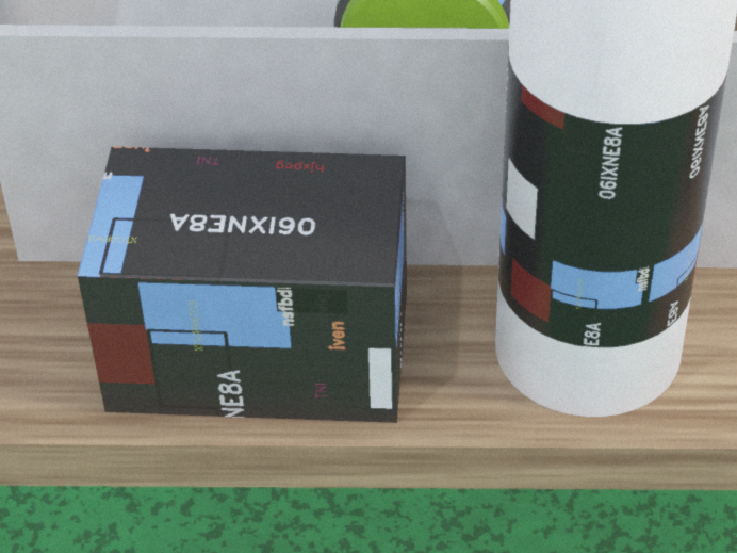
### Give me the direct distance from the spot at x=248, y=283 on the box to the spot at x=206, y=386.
6.1 cm

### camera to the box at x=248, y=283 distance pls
62.8 cm

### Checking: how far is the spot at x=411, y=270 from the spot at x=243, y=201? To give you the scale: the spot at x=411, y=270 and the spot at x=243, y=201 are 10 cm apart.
10 cm

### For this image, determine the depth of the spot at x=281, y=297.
58.2 cm

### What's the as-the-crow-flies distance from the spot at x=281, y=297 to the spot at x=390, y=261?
3.9 cm

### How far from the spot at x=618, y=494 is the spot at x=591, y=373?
101.7 cm

